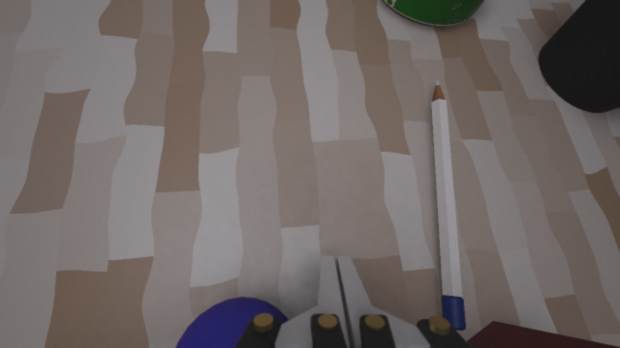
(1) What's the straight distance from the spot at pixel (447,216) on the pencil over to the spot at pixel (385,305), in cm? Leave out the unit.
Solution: 5.2
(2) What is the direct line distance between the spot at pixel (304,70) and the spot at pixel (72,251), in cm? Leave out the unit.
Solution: 14.2
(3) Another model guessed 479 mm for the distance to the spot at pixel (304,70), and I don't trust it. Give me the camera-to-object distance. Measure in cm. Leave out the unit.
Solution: 16.4
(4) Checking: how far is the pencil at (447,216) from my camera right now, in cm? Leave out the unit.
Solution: 13.6
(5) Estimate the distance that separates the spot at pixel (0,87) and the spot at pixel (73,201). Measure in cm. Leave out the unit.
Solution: 7.1
